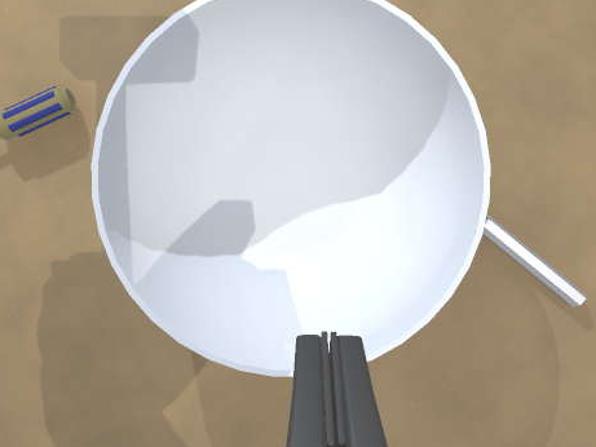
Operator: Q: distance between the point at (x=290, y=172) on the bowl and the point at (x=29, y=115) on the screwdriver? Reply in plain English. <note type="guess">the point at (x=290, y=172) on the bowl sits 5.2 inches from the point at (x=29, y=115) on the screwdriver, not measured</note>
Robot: The straight-line distance between the point at (x=290, y=172) on the bowl and the point at (x=29, y=115) on the screwdriver is 5.6 inches.
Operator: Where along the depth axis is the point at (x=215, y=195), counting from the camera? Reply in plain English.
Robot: The z-distance from the camera to the point at (x=215, y=195) is 10.6 inches.
